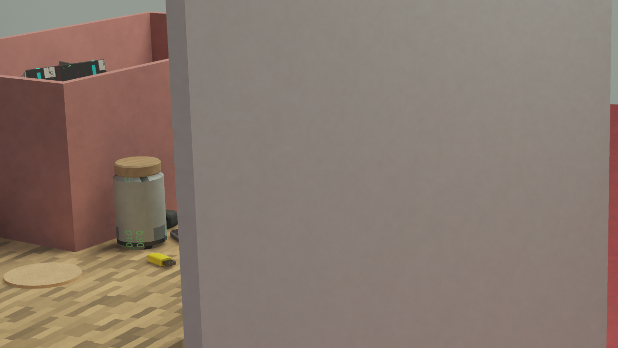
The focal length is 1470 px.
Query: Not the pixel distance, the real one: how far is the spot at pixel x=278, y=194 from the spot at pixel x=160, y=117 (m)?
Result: 0.58
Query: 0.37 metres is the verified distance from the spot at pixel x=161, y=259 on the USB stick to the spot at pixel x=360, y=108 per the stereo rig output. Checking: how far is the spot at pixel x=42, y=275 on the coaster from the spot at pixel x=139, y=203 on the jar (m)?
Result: 0.17
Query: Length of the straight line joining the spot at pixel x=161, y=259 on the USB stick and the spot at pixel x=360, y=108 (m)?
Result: 0.37
